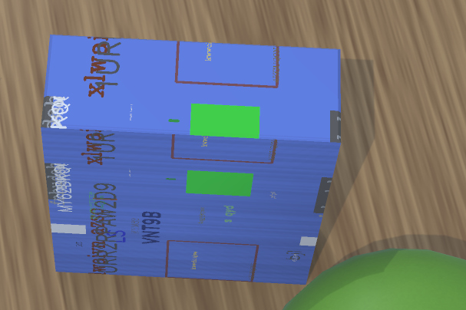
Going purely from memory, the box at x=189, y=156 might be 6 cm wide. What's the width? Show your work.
Depth ≈ 39.4 cm
Opposite edges: (44, 152), (334, 167)
Size in pixels = √((334 - 44)² + (167 - 152)²) = 290 px
Focal length ≈ 1520 px
True size = depth × size in pixels / focal length = 39.4 × 290 / 1520 = 7.5 cm
